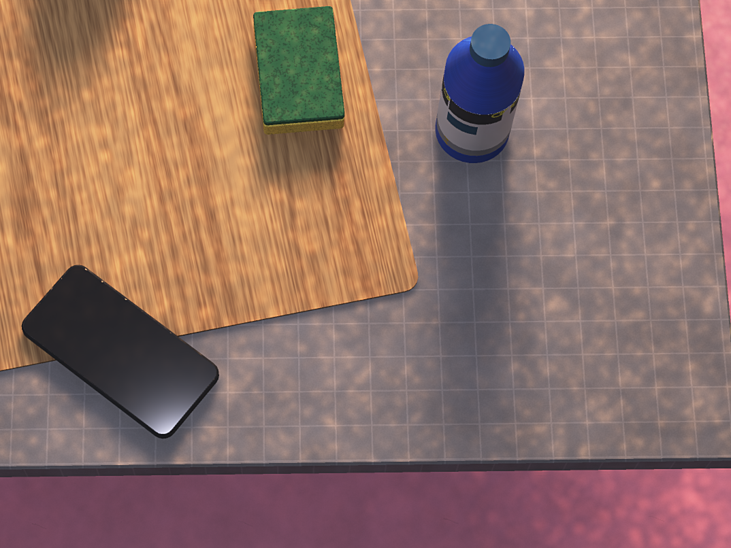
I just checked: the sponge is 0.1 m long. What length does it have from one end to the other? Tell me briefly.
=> According to the information above, 0.1 m.
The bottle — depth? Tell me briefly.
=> 1.4 m.
